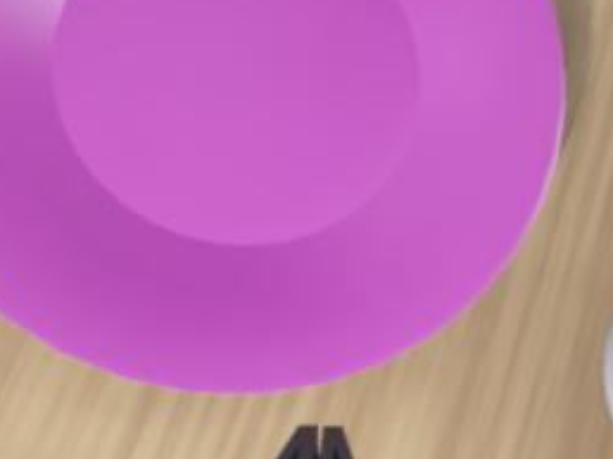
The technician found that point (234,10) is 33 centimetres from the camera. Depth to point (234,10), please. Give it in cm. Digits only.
33

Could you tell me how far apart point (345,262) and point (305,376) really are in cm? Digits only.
5

